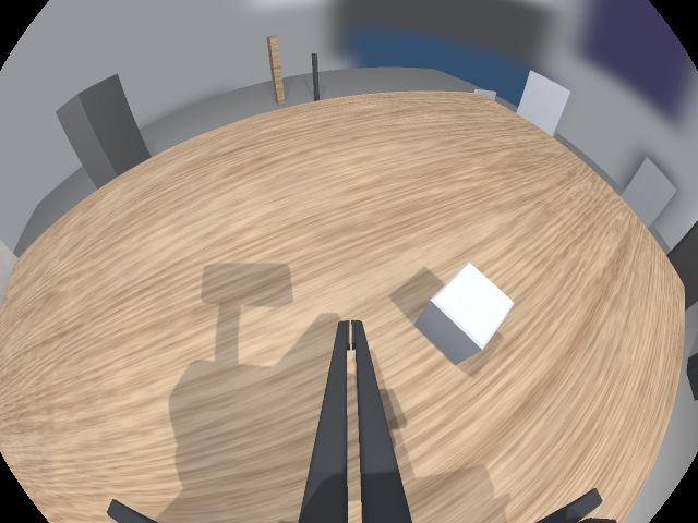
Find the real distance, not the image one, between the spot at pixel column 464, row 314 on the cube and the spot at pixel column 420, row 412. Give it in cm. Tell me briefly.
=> About 6cm, straight-line.
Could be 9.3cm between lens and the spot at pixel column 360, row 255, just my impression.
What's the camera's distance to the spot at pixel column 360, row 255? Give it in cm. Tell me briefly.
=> Close to 17.6cm.
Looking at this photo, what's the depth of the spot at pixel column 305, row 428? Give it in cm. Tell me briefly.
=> It's 11cm away.
